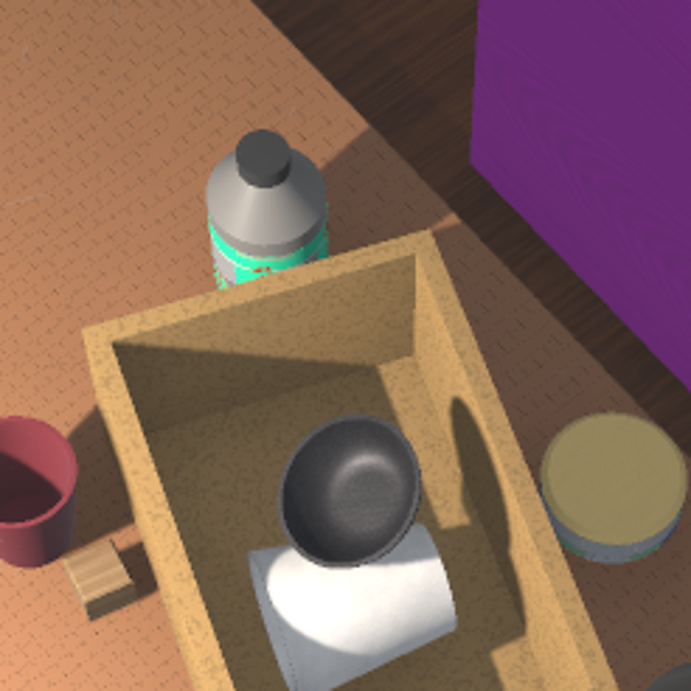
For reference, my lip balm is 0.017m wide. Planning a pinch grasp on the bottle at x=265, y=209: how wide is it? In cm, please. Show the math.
Depth ≈ 148.7 cm
Edge pixels: (208, 212), (325, 199)
Size in the image = √((325 - 208)² + (212 - 199)²) = 118 px
Focal length ≈ 2630 px
True size = depth × size in the image / focal length = 148.7 × 118 / 2630 = 6.7 cm
